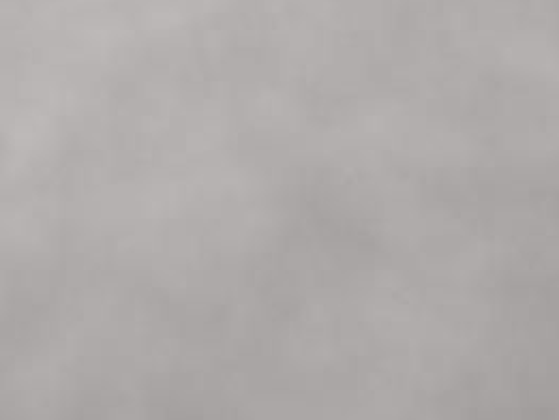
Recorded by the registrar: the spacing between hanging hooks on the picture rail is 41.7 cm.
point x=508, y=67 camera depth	37.2 cm
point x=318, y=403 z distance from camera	31.2 cm
